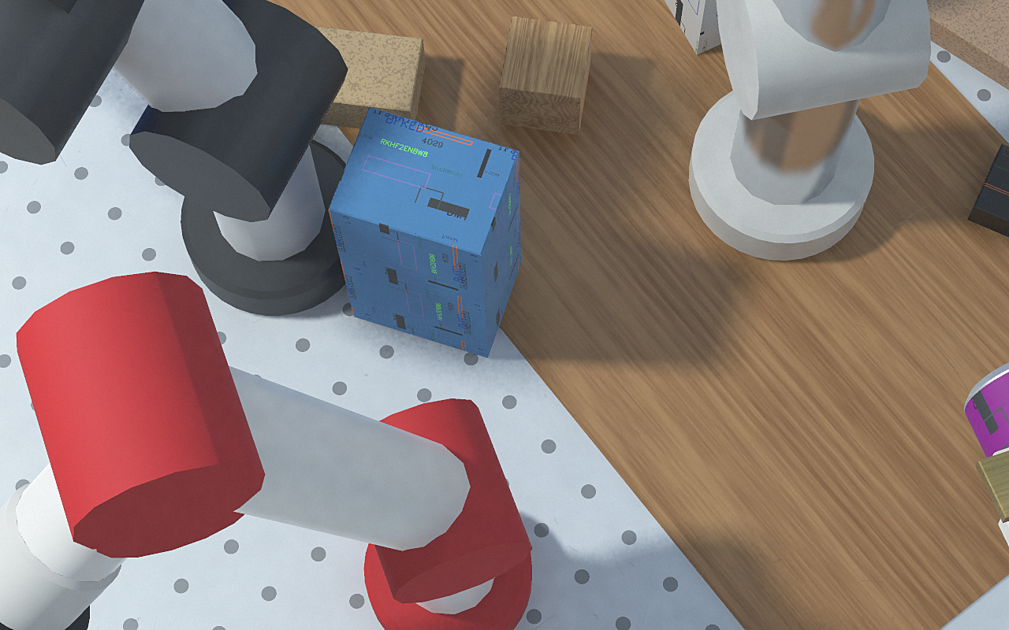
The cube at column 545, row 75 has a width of 5 cm.
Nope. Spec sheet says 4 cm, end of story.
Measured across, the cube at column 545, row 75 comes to 4 cm.
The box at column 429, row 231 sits 79 cm from the camera.
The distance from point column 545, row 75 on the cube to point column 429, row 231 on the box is 15 cm.
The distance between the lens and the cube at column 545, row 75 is 91 cm.
